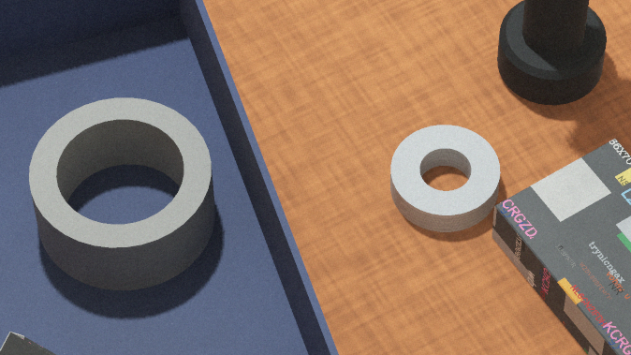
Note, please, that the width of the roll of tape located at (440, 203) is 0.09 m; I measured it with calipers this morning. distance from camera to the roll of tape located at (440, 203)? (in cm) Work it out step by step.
Actual size ≈ 9.0 cm (your figure)
Edges: (390, 178), (499, 178)
Apparent size = 499 - 390 = 109 px
Focal length ≈ 2430 px
Depth = focal length × actual size / apparent size = 2430 × 9.0 / 109 = 200.6 cm
